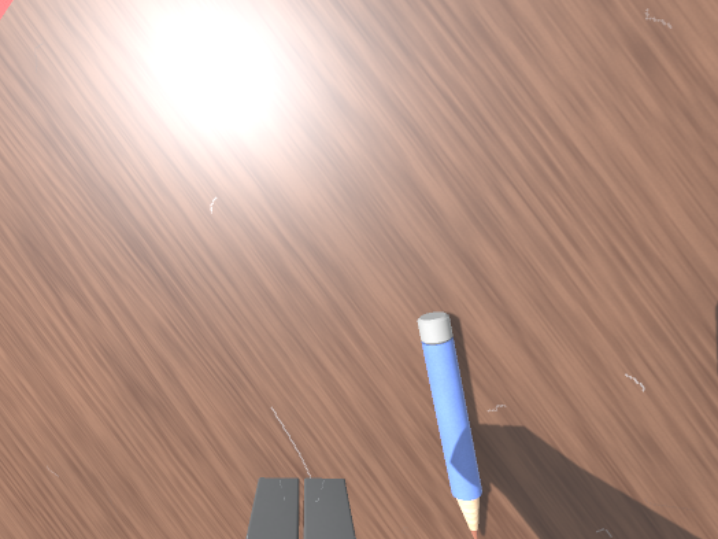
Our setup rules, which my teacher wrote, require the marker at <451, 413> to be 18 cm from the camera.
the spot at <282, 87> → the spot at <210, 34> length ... 3.6 cm.
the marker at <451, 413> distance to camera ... 17.8 cm.
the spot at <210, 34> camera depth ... 17.8 cm.
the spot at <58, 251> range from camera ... 21 cm.
